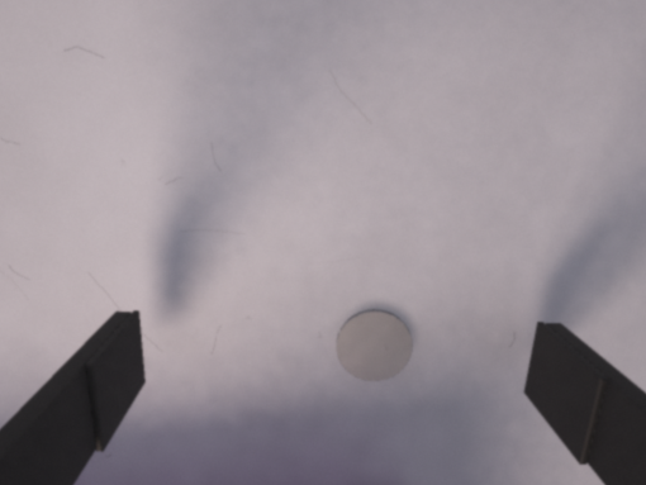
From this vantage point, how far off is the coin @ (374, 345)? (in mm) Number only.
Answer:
142
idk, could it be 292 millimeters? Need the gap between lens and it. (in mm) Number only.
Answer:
142
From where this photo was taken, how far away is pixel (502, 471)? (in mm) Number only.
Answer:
154
